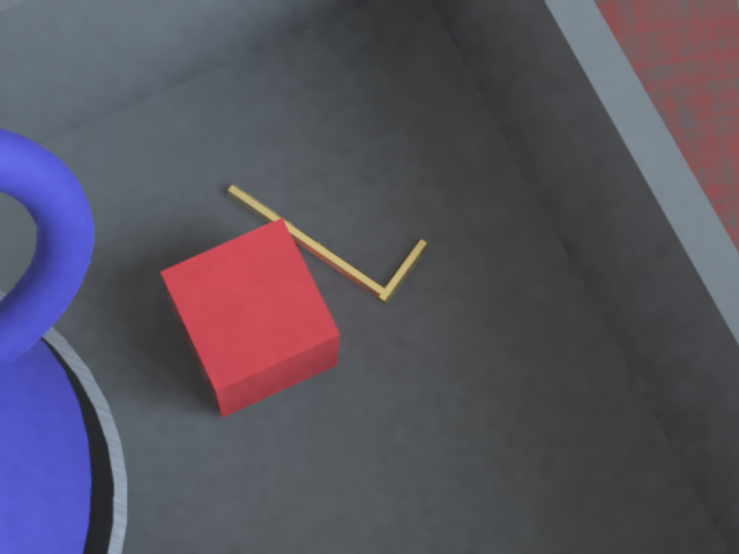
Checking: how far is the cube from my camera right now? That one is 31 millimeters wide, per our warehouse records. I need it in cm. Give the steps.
True span ≈ 3.1 cm, as given
Edge pixels: (190, 345), (316, 287)
Span in pixels = √((316 − 190)² + (345 − 287)²) = 139 px
Focal length ≈ 1550 px
Depth = focal length × true span / span in pixels = 1550 × 3.1 / 139 = 34.6 cm
